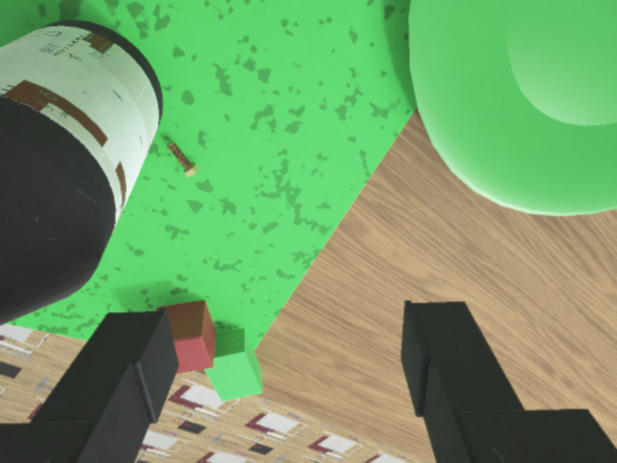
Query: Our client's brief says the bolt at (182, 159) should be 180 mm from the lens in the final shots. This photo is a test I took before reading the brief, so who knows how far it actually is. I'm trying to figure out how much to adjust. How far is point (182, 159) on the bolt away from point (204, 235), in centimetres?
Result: 5.6
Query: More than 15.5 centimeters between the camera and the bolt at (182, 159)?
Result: yes
